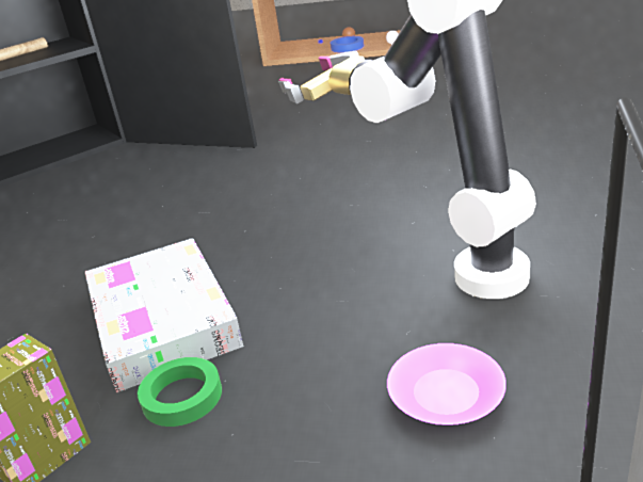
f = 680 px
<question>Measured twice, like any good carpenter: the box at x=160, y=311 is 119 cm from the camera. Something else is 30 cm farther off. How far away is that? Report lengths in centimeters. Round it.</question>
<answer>149 cm</answer>
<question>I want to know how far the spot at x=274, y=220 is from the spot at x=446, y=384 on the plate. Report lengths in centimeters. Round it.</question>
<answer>67 cm</answer>
